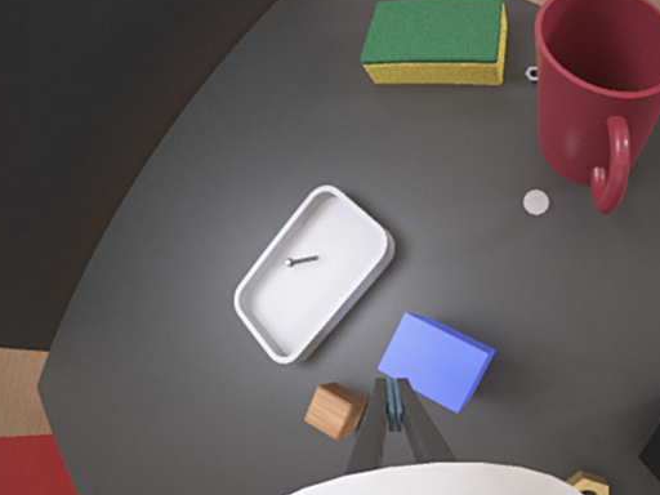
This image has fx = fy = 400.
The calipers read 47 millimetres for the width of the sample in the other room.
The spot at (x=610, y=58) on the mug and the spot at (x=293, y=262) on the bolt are 278 millimetres apart.
